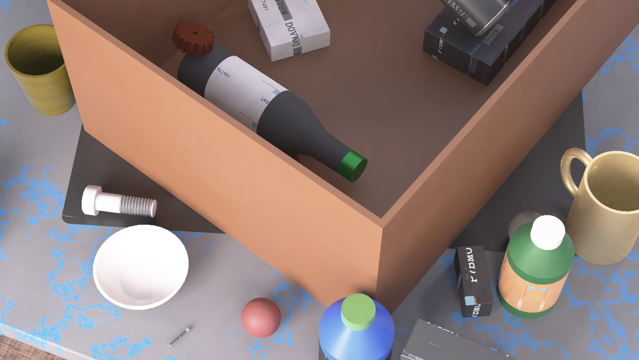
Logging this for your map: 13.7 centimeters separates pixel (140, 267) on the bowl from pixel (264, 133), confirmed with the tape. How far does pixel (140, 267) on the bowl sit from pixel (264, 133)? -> 13.7 centimeters
